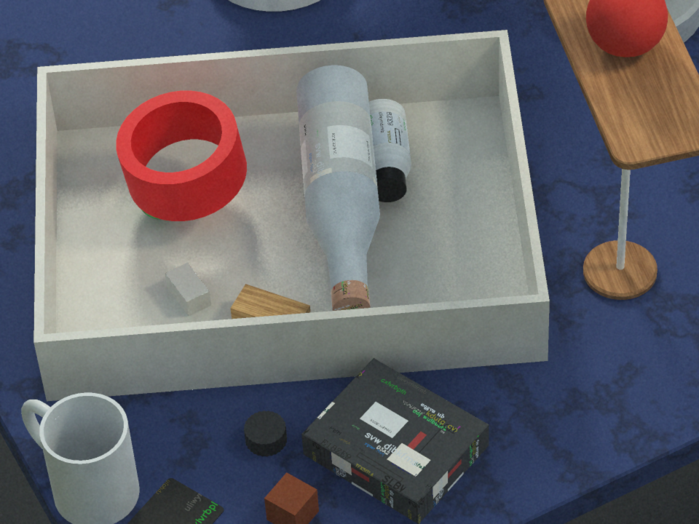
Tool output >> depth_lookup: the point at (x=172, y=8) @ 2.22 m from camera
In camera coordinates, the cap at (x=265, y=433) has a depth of 1.9 m.
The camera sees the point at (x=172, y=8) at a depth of 2.22 m.
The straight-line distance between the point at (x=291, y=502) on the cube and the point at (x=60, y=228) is 0.35 m.
